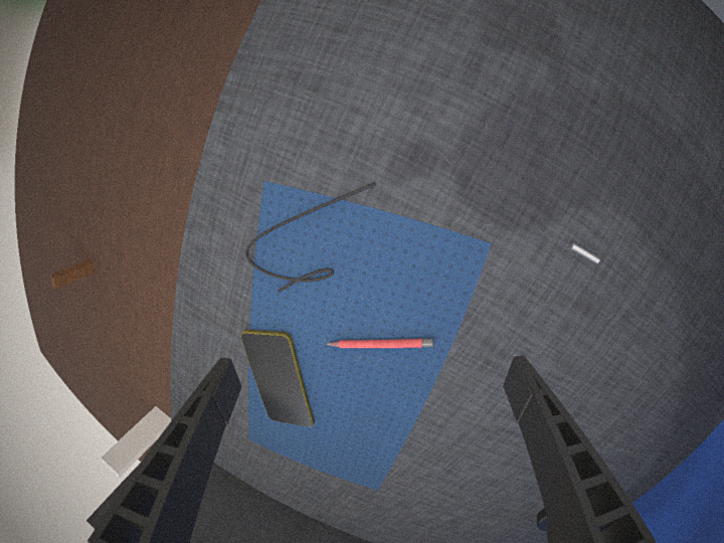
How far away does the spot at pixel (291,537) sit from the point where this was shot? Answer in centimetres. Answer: Around 48 centimetres.
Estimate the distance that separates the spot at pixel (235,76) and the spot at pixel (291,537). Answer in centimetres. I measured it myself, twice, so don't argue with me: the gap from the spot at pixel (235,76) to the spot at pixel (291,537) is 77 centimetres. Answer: 77 centimetres.
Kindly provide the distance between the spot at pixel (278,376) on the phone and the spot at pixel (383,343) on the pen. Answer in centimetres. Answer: Around 15 centimetres.
